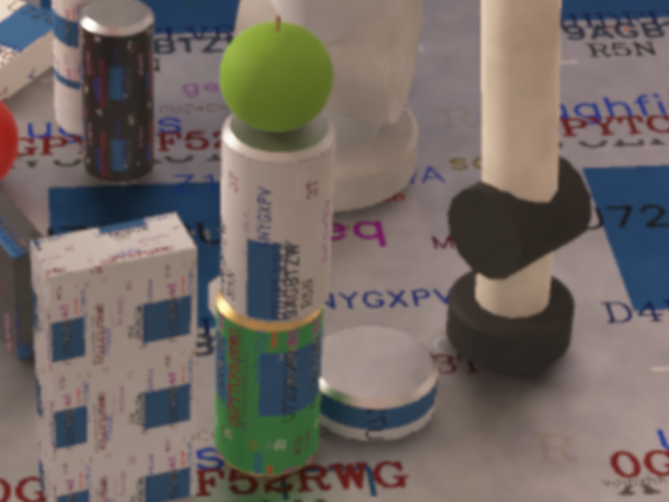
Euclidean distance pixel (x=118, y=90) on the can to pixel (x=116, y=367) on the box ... 0.36 metres
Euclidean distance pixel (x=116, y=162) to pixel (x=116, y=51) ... 0.09 metres
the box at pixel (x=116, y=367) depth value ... 1.47 metres
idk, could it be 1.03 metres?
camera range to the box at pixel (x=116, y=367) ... 1.47 metres
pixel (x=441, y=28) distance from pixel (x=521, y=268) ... 0.47 metres
